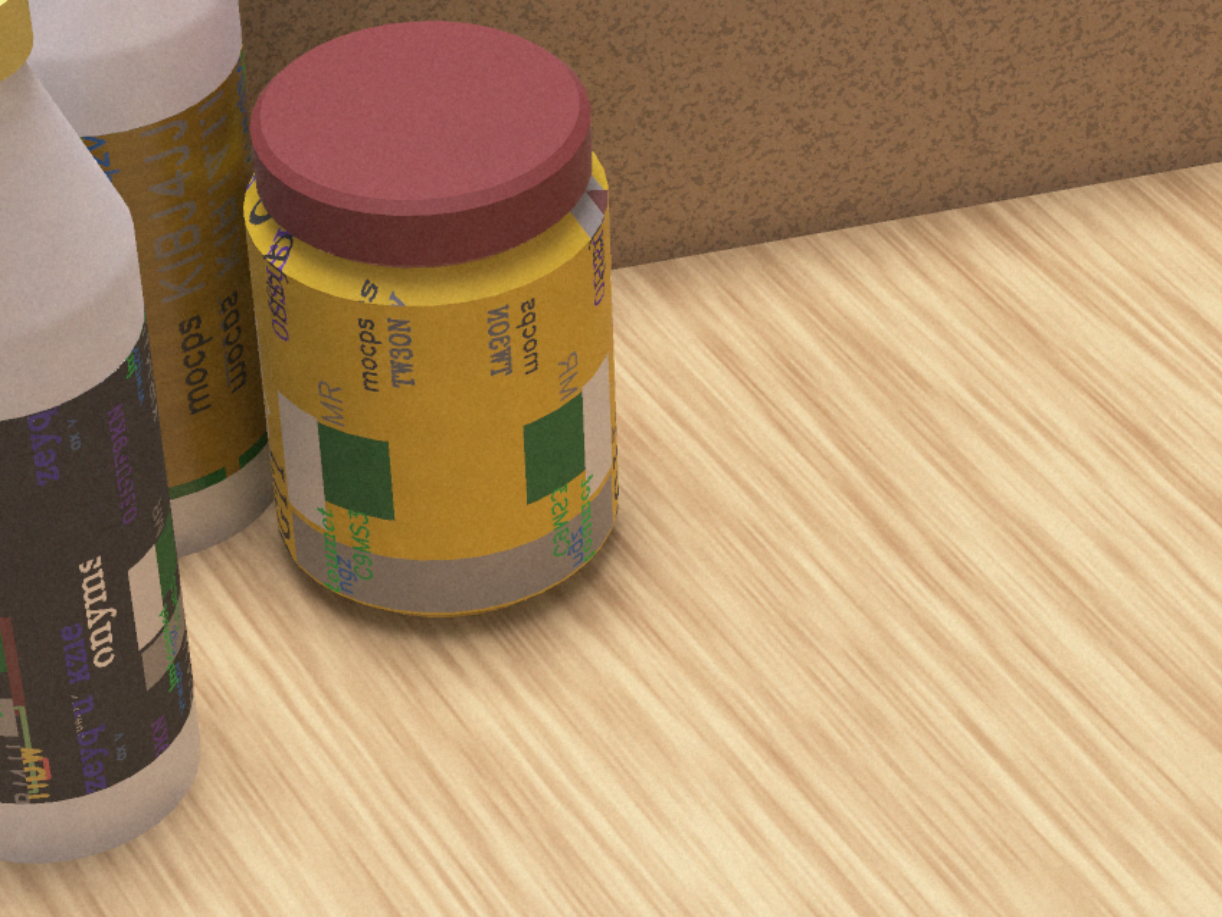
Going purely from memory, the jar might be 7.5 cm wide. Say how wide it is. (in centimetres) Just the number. 6.6
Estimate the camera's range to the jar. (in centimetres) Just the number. 69.5
